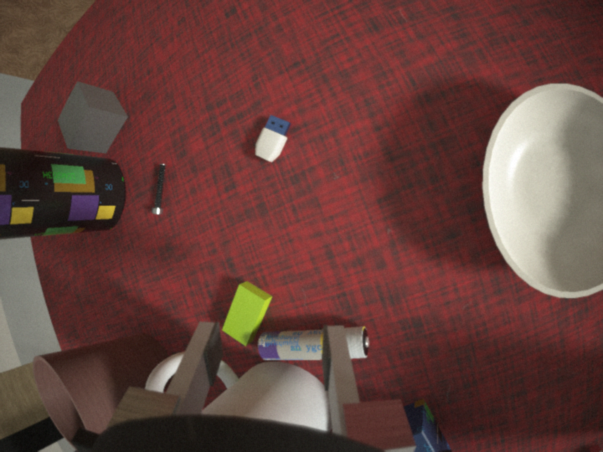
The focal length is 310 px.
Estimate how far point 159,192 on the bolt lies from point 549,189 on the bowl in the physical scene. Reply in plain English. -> Roughly 25.6 centimeters.
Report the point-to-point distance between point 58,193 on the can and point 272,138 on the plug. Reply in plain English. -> Straight line: 15.7 centimeters.
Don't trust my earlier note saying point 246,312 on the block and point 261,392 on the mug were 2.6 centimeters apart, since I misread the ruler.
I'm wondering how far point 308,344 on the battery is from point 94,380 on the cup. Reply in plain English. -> They're about 14.7 centimeters apart.
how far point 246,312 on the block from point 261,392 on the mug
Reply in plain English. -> Somewhere around 5.3 centimeters.
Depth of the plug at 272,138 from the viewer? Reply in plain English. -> Looks like 18.1 centimeters.
